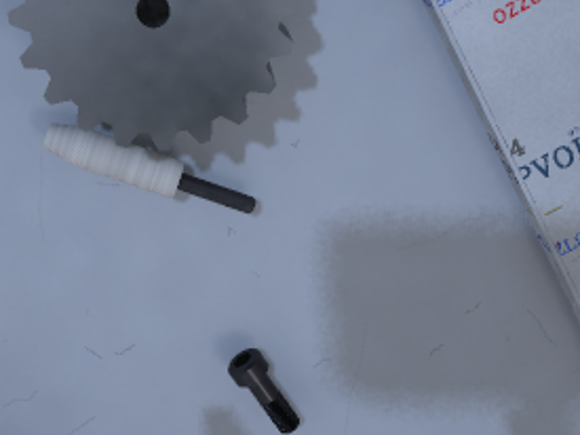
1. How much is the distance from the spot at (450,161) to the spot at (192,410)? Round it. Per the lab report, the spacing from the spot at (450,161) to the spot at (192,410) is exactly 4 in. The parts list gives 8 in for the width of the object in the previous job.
I get 4 in.
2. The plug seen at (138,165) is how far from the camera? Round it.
The depth is 7 in.
